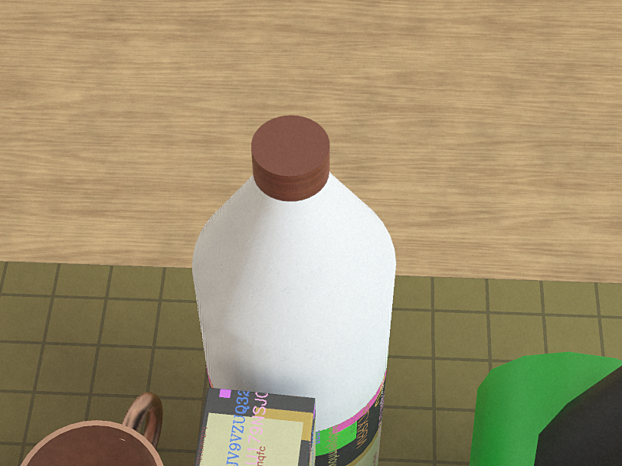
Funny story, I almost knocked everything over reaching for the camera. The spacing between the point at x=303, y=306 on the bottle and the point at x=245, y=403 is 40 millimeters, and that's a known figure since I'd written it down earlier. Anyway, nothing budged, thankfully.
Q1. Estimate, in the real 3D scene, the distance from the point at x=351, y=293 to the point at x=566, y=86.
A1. 1141 millimeters

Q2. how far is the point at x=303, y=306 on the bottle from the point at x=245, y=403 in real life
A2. 40 millimeters

